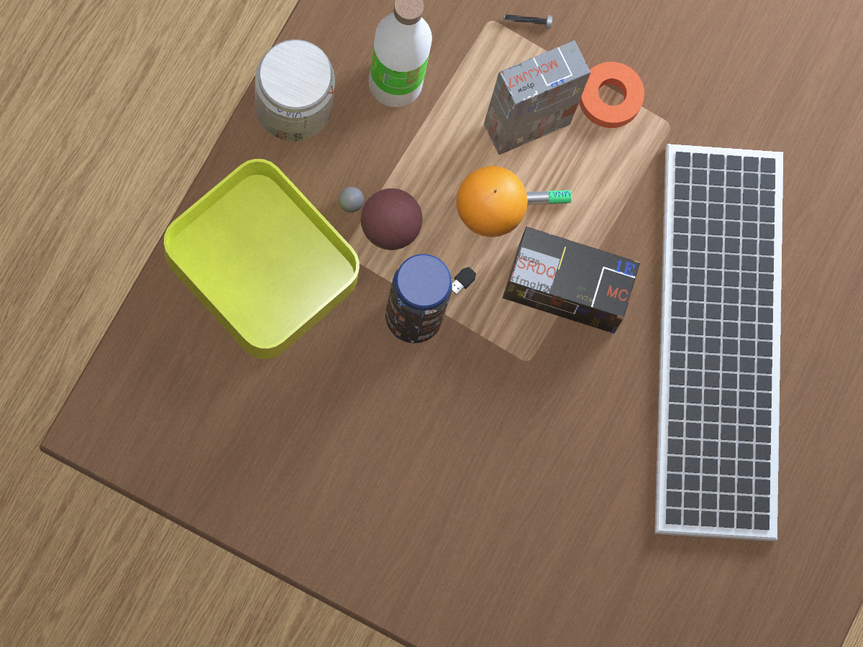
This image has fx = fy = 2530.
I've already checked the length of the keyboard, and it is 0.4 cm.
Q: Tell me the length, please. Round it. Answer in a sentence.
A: About 0.4 metres, going by the photo. Is 0.4 cm a typo?
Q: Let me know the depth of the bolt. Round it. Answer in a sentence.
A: Its depth is about 2.8 metres.
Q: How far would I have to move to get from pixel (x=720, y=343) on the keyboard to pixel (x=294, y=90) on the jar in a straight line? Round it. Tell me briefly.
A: Approximately 0.5 metres.
